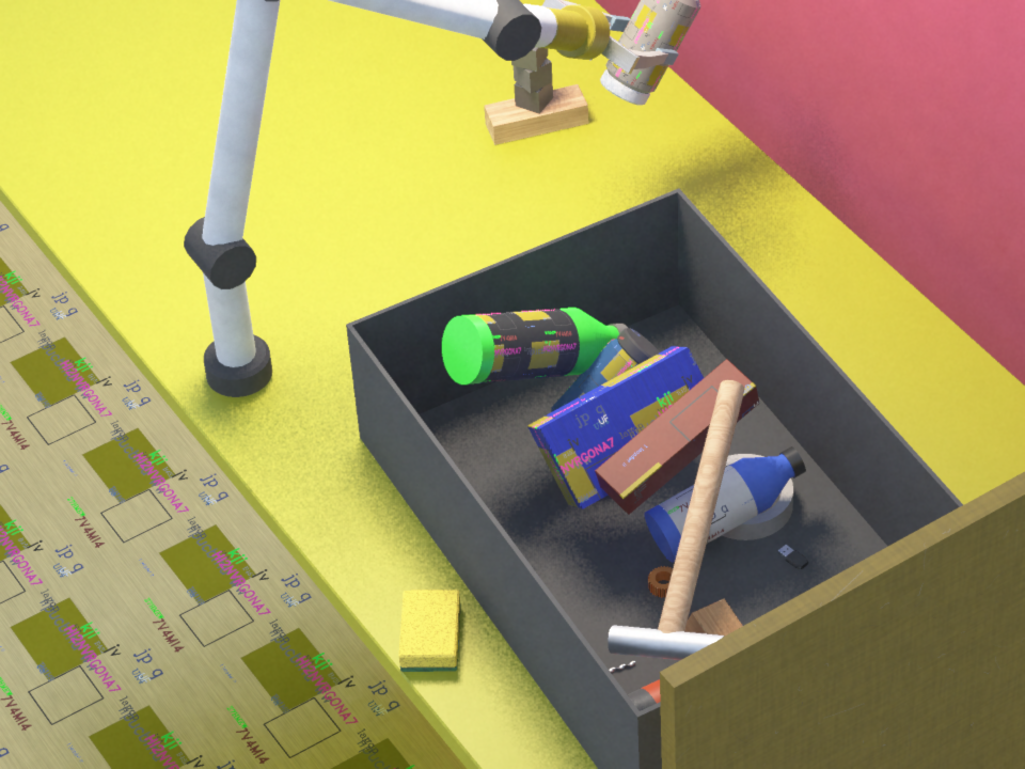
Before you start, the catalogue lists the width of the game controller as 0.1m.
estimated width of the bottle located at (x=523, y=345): 0.07m
